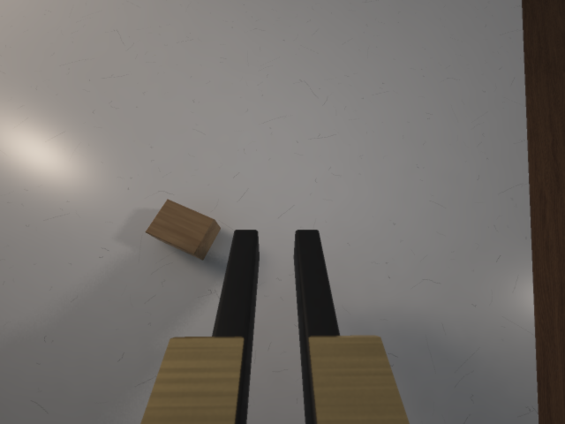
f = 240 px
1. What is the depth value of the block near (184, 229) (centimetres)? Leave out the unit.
13.3
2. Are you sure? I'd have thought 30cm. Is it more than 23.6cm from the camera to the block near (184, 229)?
no
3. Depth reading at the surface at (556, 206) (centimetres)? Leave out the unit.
116
